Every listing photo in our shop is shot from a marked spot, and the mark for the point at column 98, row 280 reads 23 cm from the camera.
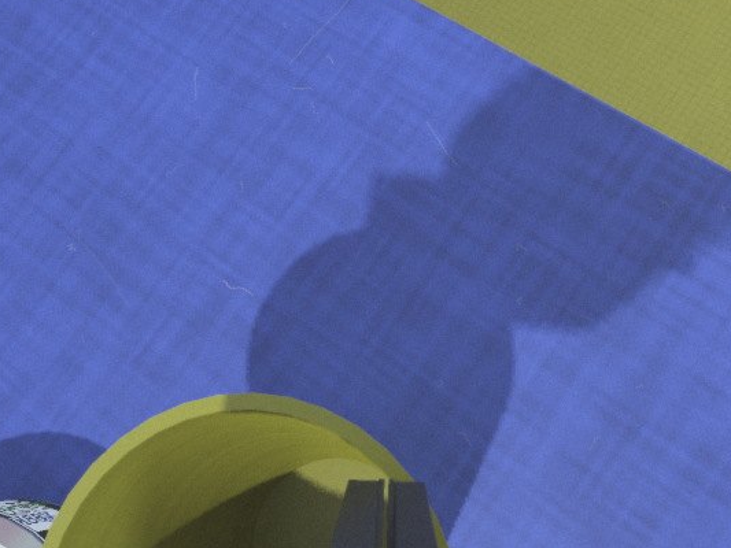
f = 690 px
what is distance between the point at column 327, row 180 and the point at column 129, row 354 Approx. 8 cm.
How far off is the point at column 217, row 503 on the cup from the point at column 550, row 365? Approx. 10 cm.
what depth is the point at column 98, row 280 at 23 cm.
